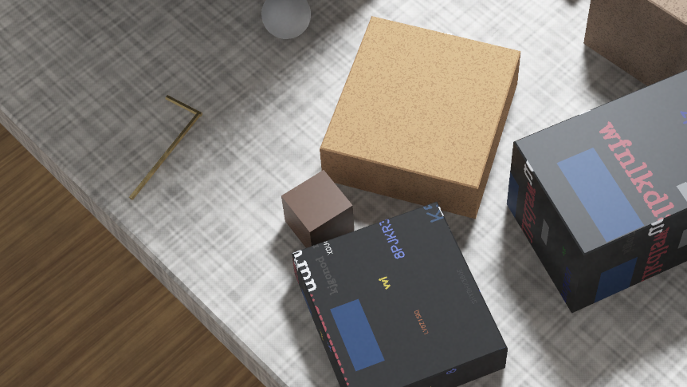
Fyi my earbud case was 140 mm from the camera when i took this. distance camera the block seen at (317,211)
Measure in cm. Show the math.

Actual span ~ 3.4 cm
Endpoints: (291, 228), (344, 196)
Span in the image = sqrt((344 - 291)**2 + (228 - 196)**2) = 62 px
Focal length ~ 1420 px
Distance from the camera = focal length * actual span / span in the image = 1420 * 3.4 / 62 = 77.9 cm
